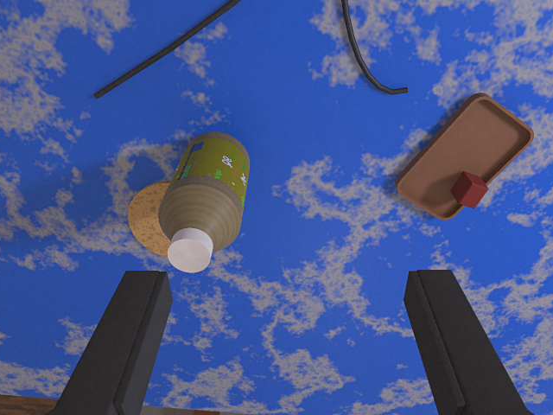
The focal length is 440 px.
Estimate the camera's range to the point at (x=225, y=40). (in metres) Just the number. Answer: 0.368
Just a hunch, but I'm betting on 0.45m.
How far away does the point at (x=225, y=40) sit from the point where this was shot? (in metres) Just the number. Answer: 0.368
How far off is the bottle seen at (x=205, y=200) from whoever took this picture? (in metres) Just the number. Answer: 0.322
